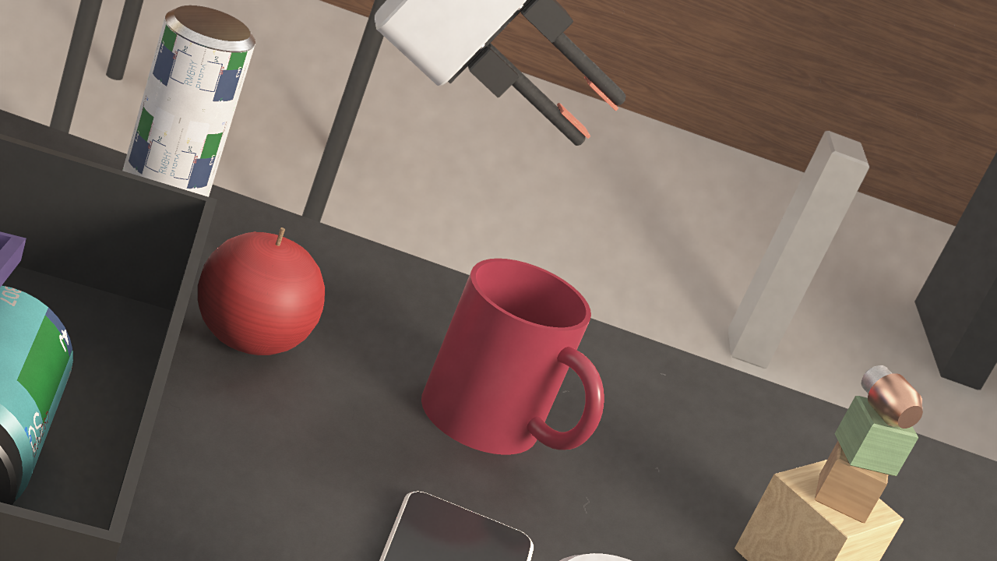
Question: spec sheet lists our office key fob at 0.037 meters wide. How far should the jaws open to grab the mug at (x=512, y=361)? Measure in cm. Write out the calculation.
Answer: Distance: about 88.2 cm
Endpoints: (446, 334), (603, 396)
Size in the image = sqrt((603 - 446)^2 + (396 - 334)^2) = 169 px
Focal length: about 1630 px
Actual size = distance * size in the image / focal length = 88.2 * 169 / 1630 = 9.1 cm
